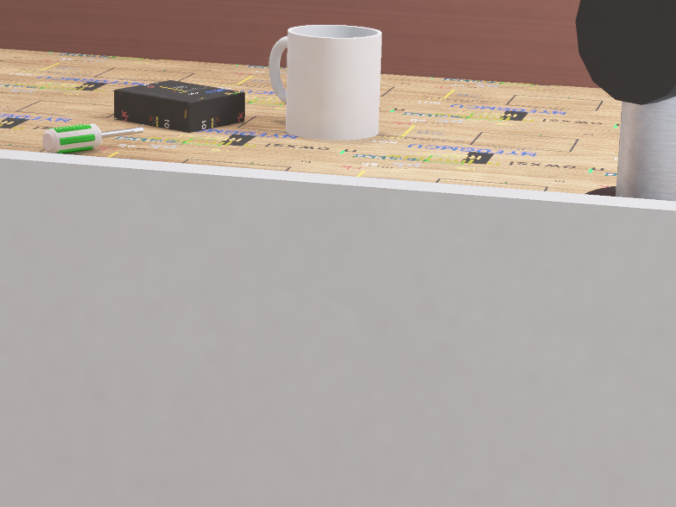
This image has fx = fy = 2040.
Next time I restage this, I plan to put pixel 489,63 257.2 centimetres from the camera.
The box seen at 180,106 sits 182.5 centimetres from the camera.
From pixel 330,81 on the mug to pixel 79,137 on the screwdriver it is 23.3 centimetres.
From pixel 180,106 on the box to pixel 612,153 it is 38.7 centimetres.
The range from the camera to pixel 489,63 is 214.7 centimetres.
